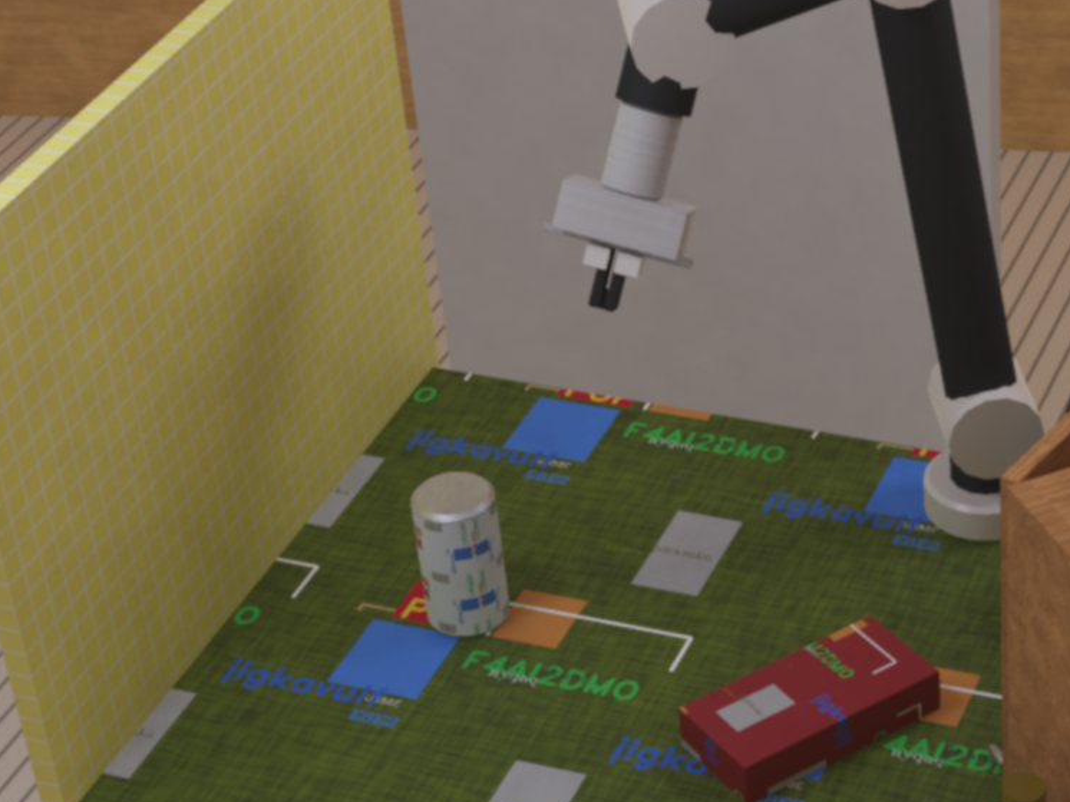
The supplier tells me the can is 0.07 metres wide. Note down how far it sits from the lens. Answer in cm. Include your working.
Physical span ≈ 7.0 cm (as stated)
Opposite edges: (419, 559), (501, 549)
Apparent span = √((501 - 419)² + (559 - 549)²) = 83 px
Focal length ≈ 2970 px
Depth = focal length · physical span / apparent span = 2970 · 7.0 / 83 = 250.5 cm
